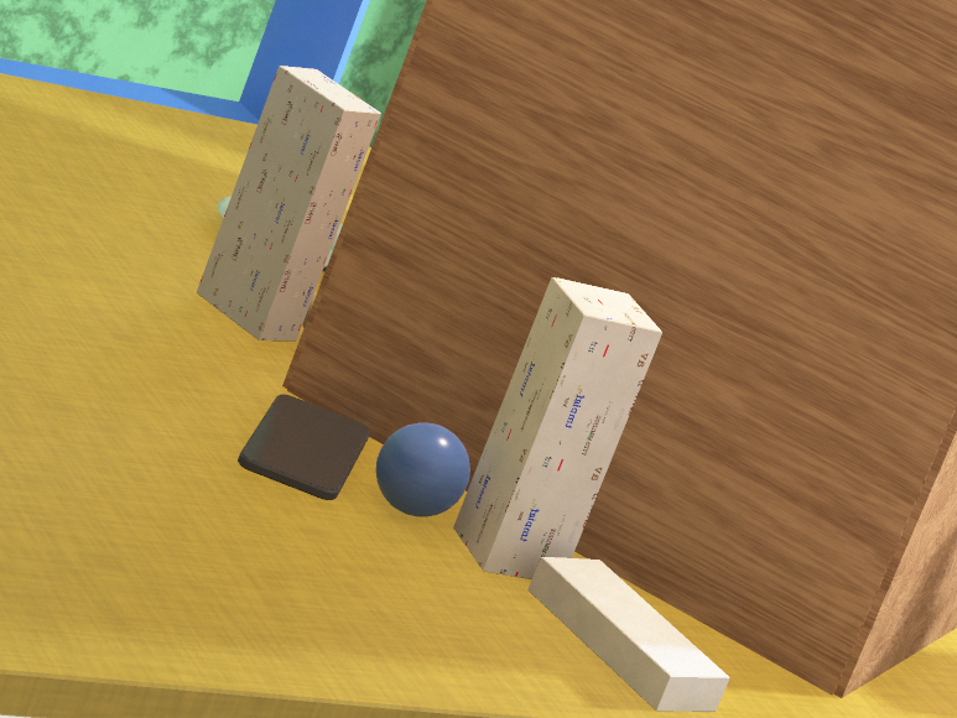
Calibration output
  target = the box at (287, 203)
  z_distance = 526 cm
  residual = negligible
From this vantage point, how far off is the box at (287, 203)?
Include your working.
Depth ≈ 526.0 cm, as given
So the depth is 526.0 cm.
